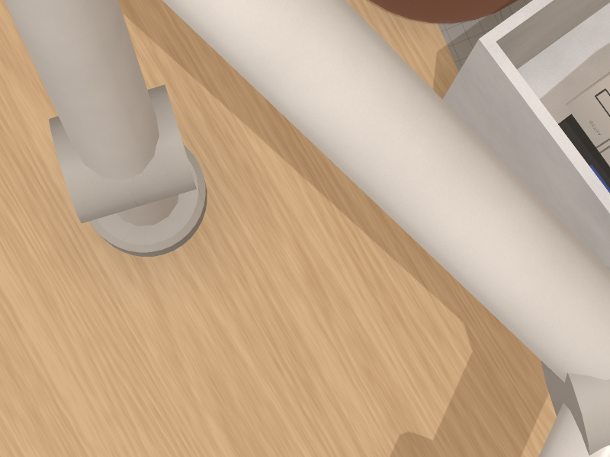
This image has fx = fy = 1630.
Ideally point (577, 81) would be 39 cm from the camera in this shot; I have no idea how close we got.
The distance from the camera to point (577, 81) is 96.9 cm.
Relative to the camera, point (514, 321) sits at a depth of 57.2 cm.
